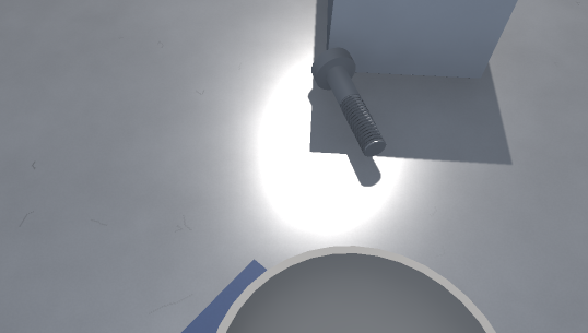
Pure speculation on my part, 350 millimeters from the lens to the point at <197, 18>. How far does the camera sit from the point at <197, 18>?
Approximately 310 millimeters.

